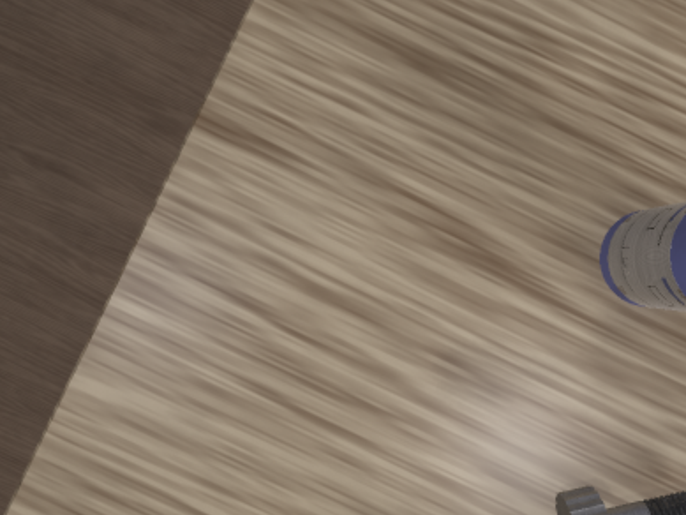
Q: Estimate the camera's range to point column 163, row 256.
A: Maybe 48.9 centimetres.
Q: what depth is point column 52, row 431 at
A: Maybe 48.7 centimetres.
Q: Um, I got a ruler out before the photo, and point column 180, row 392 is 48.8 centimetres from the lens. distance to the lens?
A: According to the information above, 48.8 centimetres.
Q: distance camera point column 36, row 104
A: It's 109.3 centimetres away.
